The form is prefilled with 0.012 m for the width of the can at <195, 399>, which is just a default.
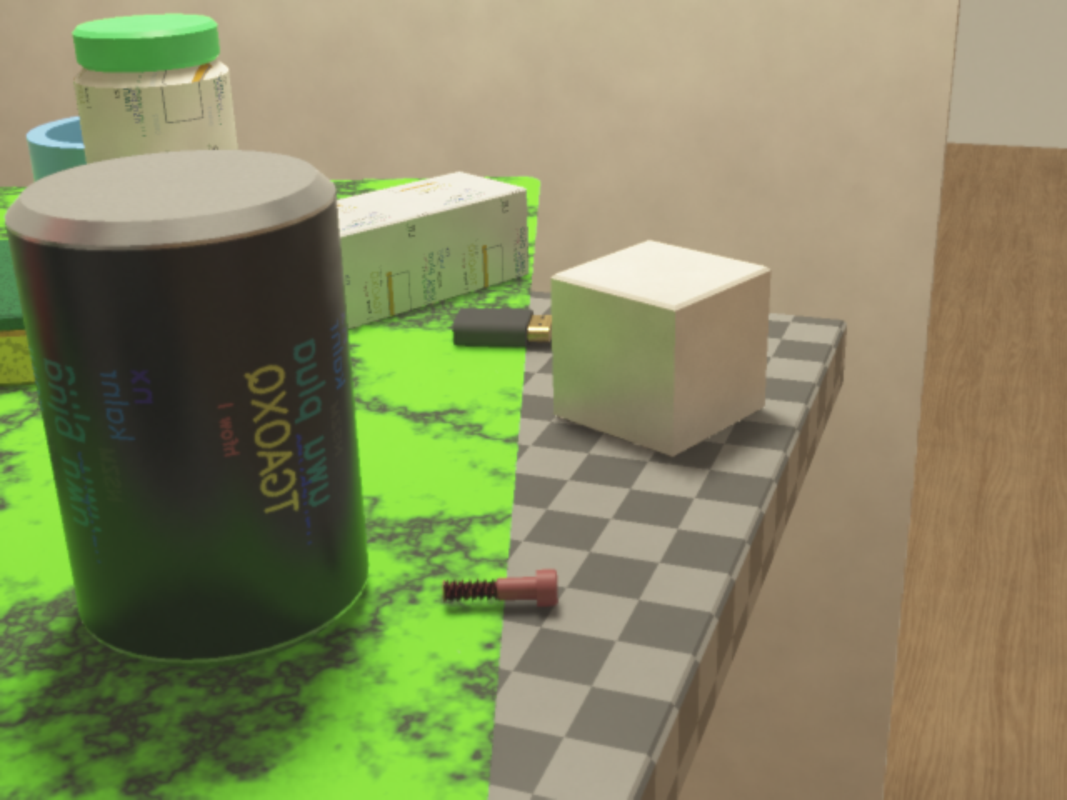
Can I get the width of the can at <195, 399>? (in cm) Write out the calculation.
Depth ≈ 31.1 cm
Edges: (44, 427), (352, 389)
Size in pixels = sqrt((352 - 44)^2 + (427 - 389)^2) = 310 px
Focal length ≈ 1330 px
Actual size = depth * size in pixels / focal length = 31.1 * 310 / 1330 = 7.2 cm
